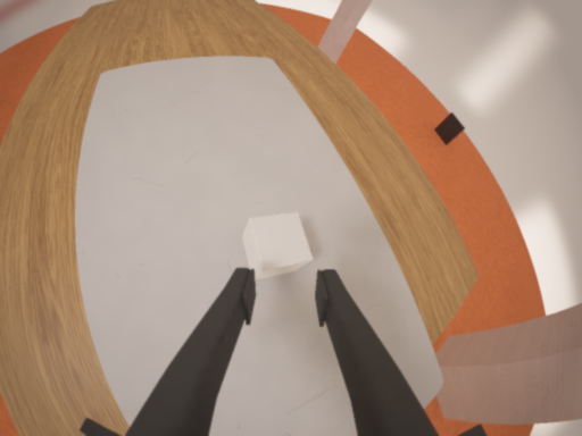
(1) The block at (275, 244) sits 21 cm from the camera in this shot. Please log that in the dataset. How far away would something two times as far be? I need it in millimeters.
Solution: 420
